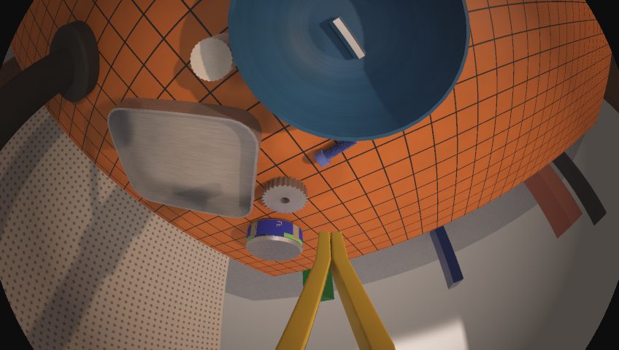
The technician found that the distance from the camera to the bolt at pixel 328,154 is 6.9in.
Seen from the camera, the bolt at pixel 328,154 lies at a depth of 6.9in.
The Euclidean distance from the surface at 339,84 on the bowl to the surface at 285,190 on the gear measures 4.6in.
